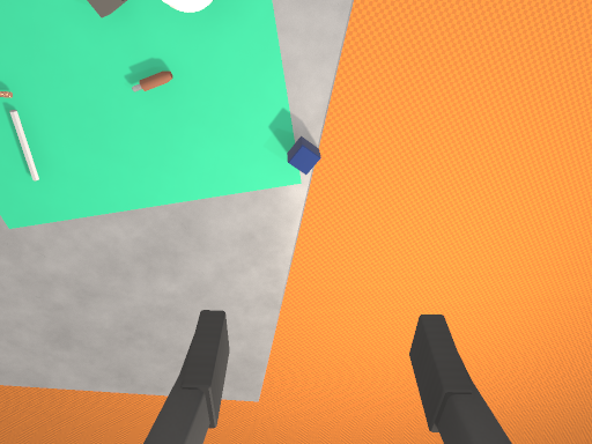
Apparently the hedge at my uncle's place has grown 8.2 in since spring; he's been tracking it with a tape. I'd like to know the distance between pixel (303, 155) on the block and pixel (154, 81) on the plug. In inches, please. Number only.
6.6
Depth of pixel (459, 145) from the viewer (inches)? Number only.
46.3
